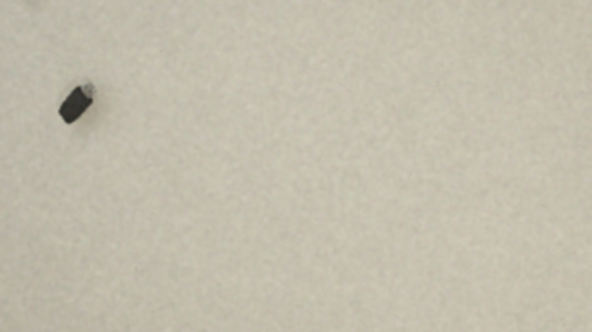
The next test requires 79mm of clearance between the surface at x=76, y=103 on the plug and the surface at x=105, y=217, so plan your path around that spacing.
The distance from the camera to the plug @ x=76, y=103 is 298mm.
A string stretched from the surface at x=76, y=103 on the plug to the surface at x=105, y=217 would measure 68mm.
